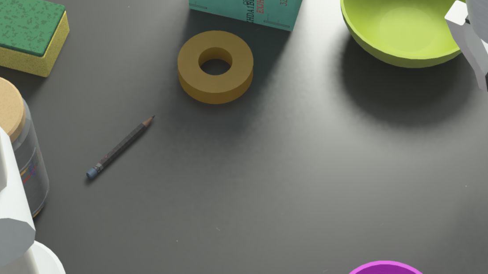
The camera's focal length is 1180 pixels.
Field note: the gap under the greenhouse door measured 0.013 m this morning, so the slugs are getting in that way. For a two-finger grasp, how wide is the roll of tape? 0.069 m or so.
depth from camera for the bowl It's roughly 1.148 m from the lens.
